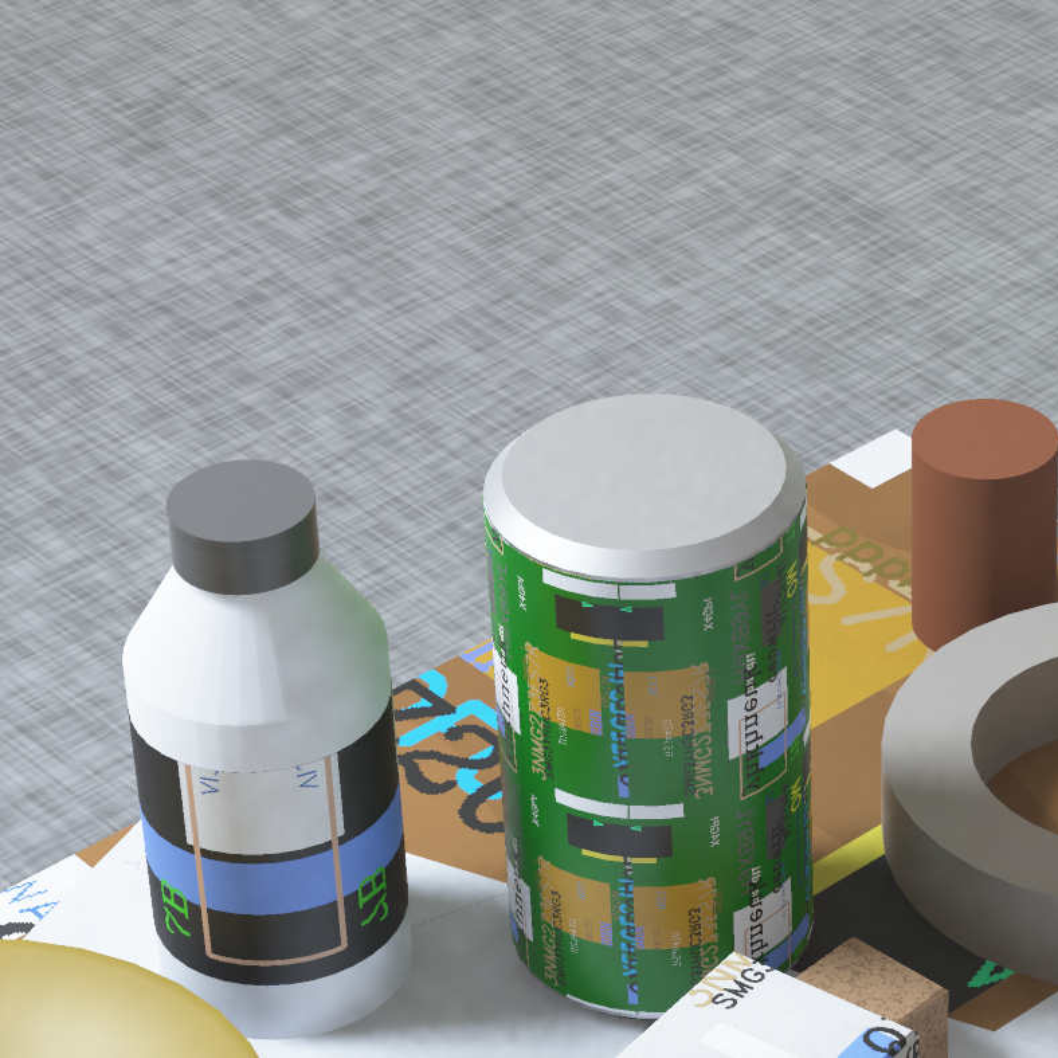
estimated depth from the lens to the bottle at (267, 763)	91.8 centimetres.
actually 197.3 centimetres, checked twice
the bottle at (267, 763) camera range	197.3 centimetres.
